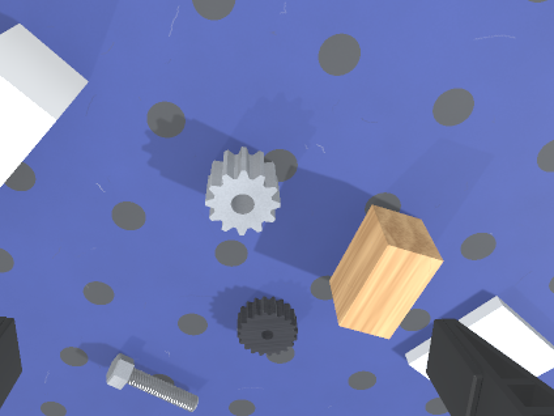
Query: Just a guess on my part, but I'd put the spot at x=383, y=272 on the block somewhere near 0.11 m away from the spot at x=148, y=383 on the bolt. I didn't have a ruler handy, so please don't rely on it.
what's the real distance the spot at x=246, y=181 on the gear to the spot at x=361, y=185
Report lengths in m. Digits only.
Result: 0.058
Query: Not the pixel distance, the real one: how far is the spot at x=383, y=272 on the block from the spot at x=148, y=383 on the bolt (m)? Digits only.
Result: 0.152
